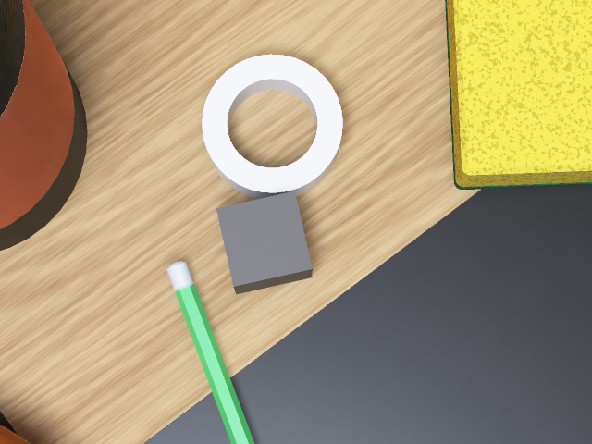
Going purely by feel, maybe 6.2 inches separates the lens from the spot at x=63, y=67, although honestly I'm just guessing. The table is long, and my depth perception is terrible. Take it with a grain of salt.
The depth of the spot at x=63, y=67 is 24.6 inches.
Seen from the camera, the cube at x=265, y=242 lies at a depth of 25.4 inches.
